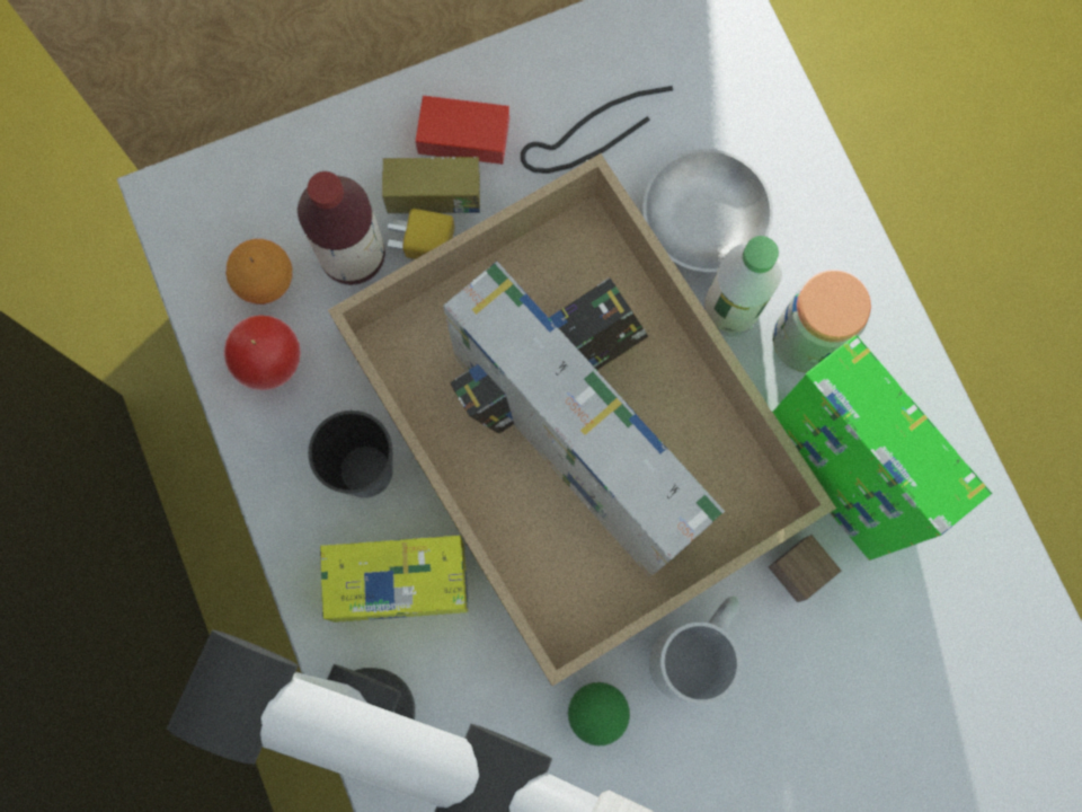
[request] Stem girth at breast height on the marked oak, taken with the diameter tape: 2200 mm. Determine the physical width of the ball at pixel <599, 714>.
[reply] 54 mm.
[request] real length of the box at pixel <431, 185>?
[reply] 94 mm.
